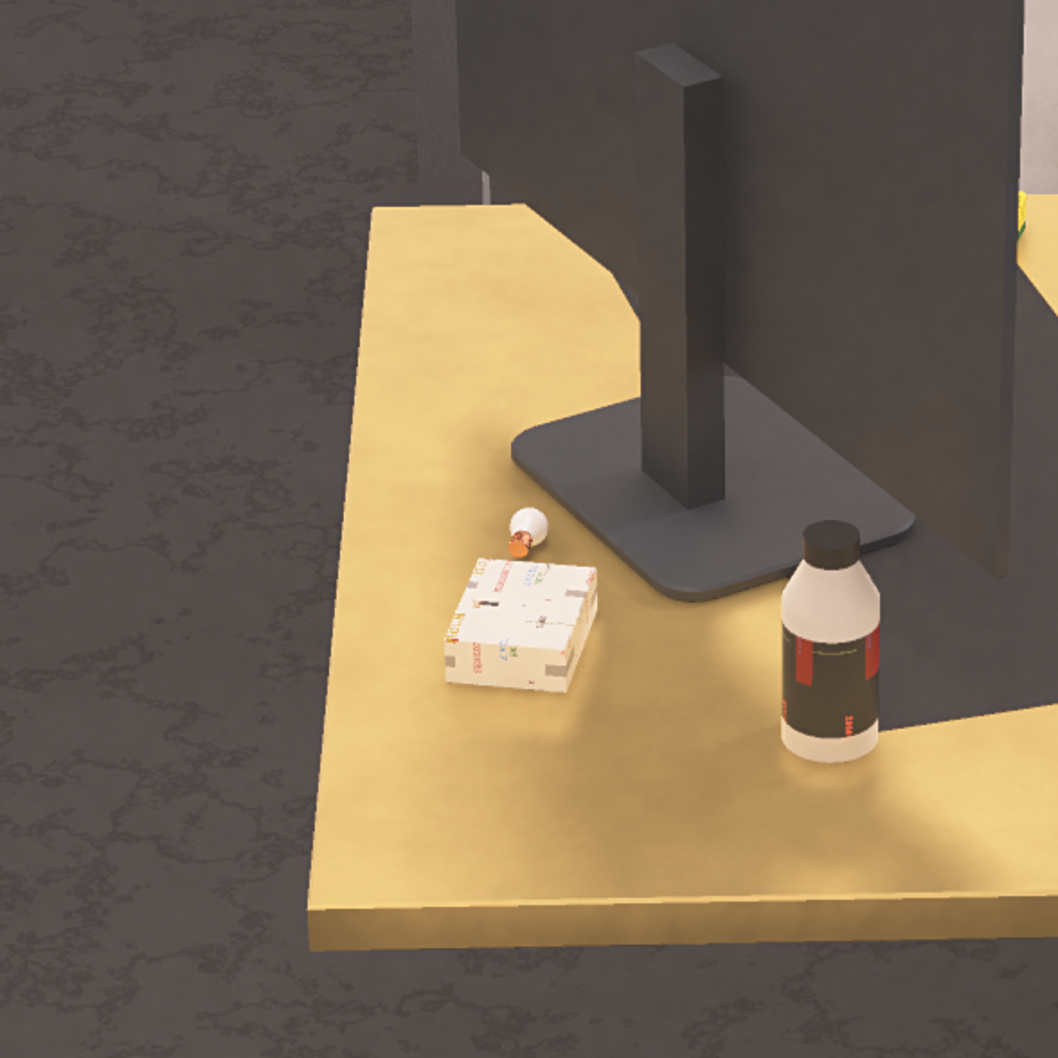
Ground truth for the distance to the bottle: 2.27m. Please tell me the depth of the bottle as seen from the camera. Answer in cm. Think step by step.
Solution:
Distance from the camera ≈ 227.0 cm (from the question)
Answer: 227.0 cm
